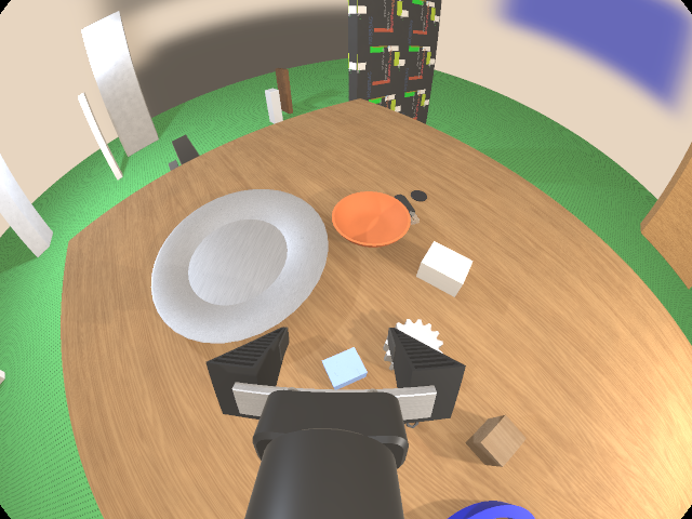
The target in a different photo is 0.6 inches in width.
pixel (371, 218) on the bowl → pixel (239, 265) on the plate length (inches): 6.7
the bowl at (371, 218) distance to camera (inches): 12.9
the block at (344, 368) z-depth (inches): 8
